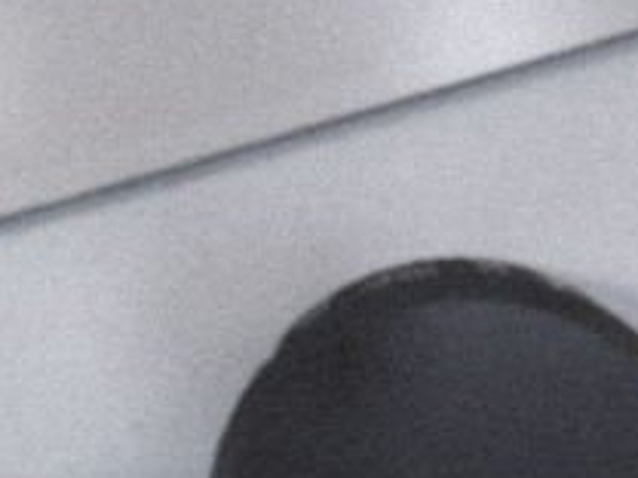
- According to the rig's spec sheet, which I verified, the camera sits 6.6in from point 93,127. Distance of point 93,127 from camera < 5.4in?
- No.
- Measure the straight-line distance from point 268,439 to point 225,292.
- 1.4in
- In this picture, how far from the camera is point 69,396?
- Depth: 6.8in.
